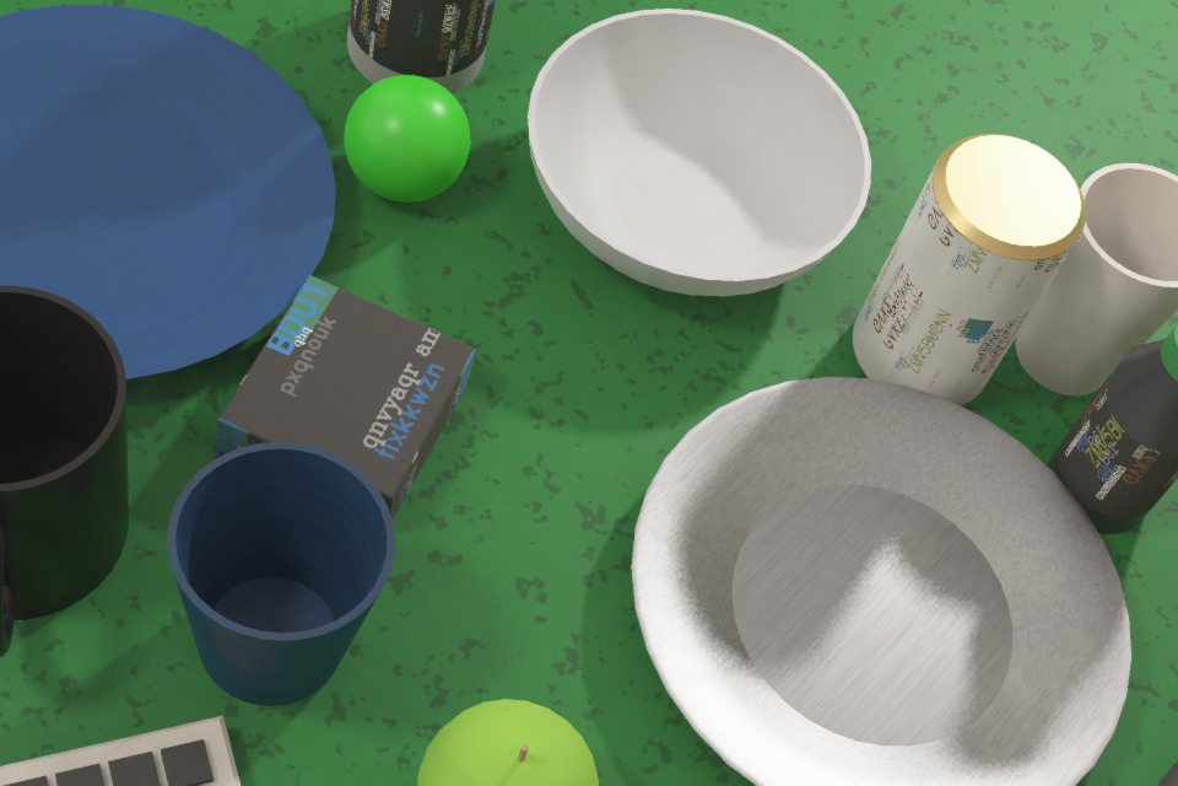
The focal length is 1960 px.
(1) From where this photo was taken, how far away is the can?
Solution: 804 millimetres.
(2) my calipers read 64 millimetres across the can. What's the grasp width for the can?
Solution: 64 millimetres.
